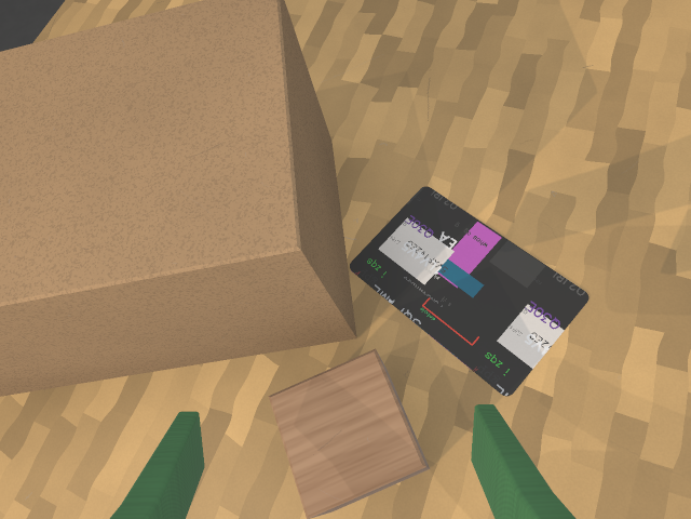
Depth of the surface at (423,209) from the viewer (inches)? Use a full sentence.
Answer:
The distance from the camera to the surface at (423,209) is 8.9 inches.
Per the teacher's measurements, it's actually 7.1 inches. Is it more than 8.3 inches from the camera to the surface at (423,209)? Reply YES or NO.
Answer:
NO
